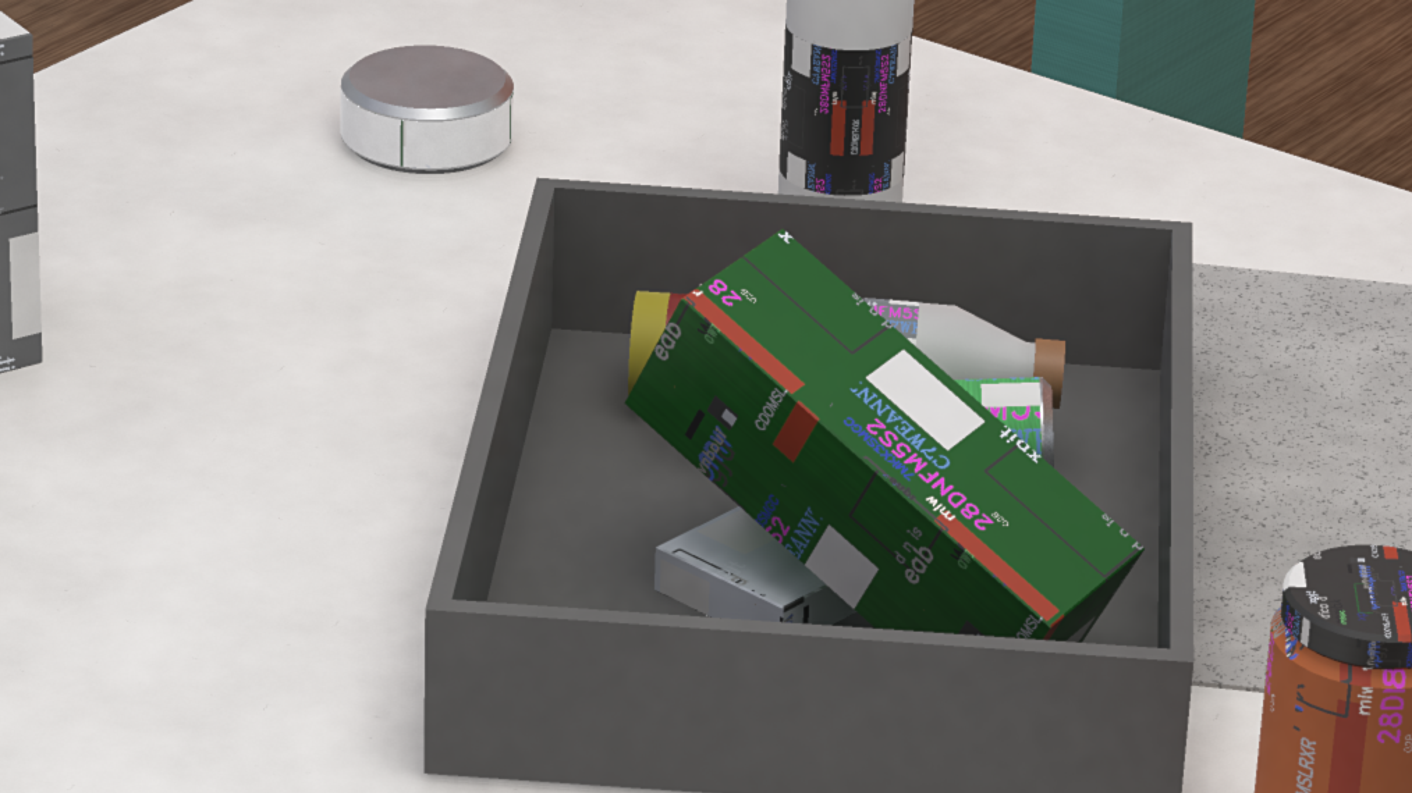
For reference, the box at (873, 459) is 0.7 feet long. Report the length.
0.7 feet
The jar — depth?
6.5 feet
